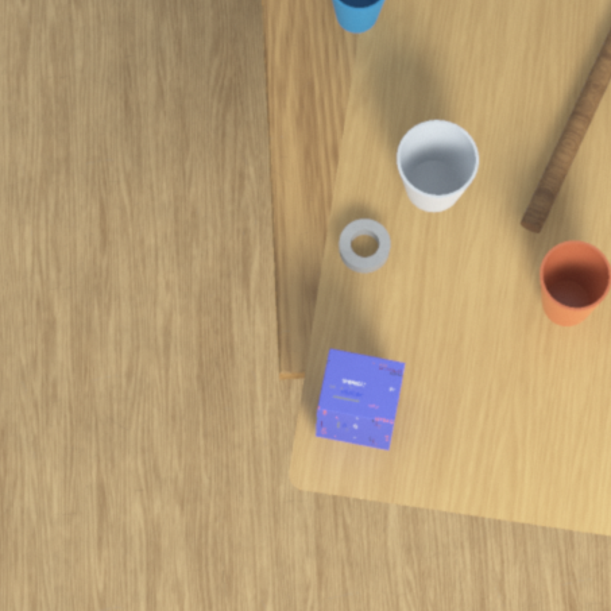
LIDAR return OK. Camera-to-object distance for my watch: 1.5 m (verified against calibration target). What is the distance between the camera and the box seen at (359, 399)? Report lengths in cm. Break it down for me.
Actual size ≈ 7.9 cm
Endpoints: (322, 392), (397, 406)
Apparent size = sqrt((397 - 322)^2 + (406 - 392)^2) = 76 px
Focal length ≈ 2800 px
Distance = focal length * actual size / apparent size = 2800 * 7.9 / 76 = 291.1 cm
